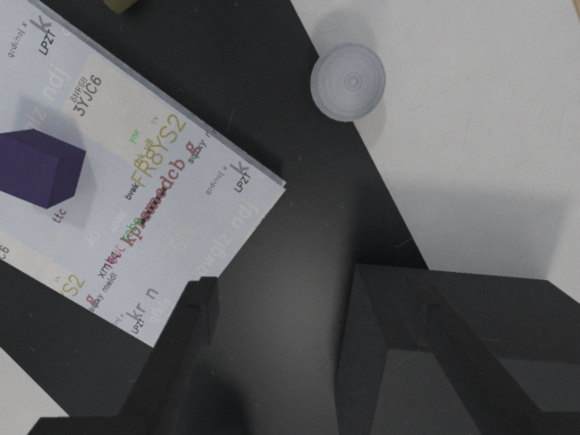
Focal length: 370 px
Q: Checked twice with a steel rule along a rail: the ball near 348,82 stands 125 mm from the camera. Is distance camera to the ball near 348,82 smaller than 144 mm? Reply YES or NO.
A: YES.
